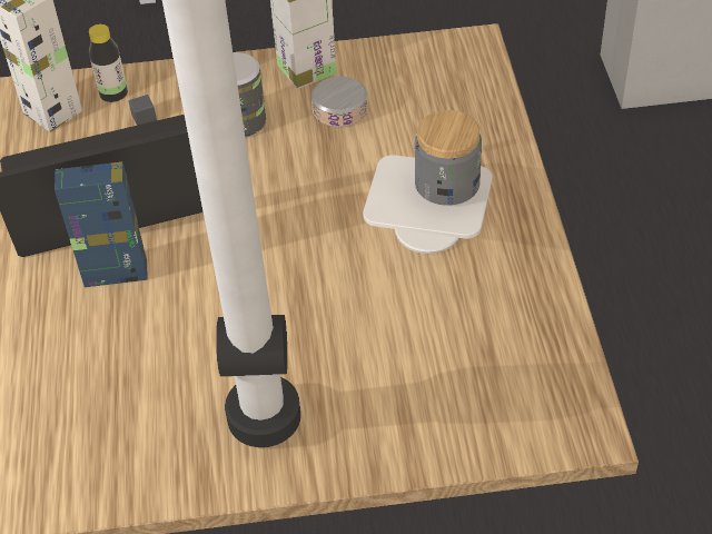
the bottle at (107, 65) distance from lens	1.92 m
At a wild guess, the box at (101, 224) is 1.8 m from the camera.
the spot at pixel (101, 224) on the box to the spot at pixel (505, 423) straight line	0.57 m
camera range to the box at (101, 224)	1.64 m
